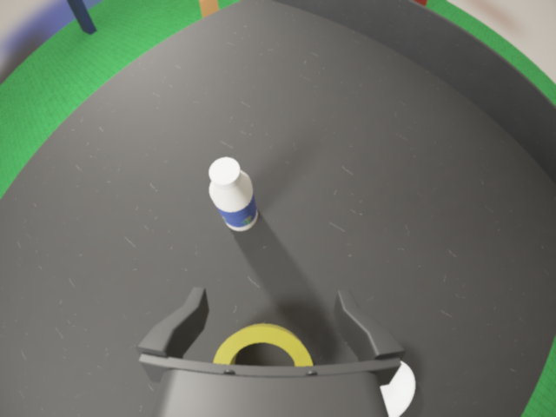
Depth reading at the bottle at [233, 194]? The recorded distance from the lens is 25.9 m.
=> It looks closer to 25.9 cm, so I'd double-check that 25.9 m.
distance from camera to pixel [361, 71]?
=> Approximately 47.9 cm.
